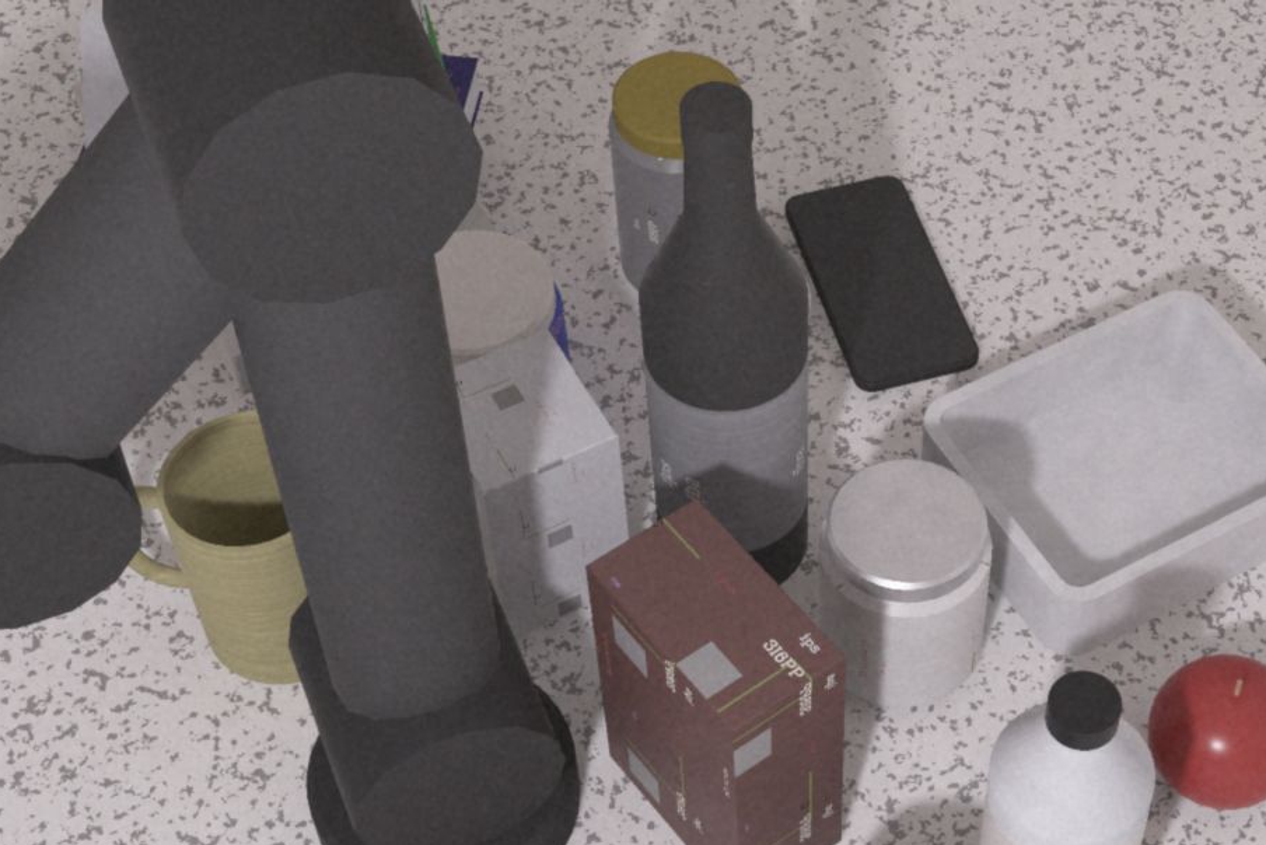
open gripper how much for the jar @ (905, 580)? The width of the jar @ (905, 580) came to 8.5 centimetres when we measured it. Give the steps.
Actual size ≈ 8.5 cm (given)
No estimate is needed, so the answer is 8.5 cm.
